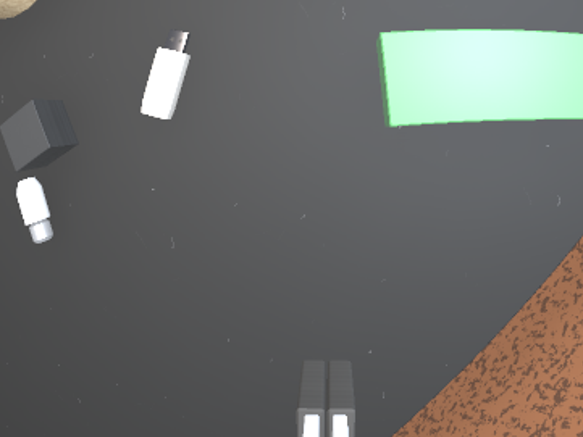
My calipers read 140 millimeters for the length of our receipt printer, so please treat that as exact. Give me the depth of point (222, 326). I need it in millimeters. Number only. 265
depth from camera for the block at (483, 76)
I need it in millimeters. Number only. 192
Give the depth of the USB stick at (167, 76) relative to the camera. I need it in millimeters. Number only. 228
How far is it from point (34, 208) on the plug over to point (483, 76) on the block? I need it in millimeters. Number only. 273
